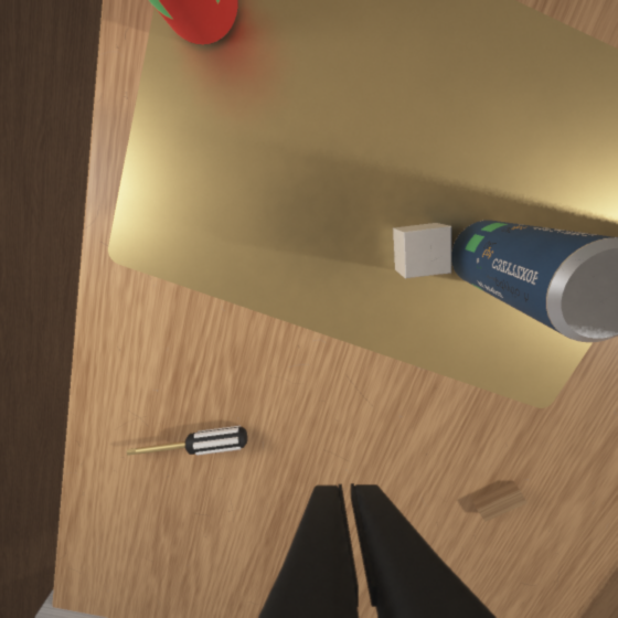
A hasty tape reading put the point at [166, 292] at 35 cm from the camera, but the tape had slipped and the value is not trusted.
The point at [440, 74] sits 26 cm from the camera.
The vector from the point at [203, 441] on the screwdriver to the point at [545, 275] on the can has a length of 30 cm.
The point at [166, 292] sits 31 cm from the camera.
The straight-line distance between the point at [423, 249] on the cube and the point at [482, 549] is 36 cm.
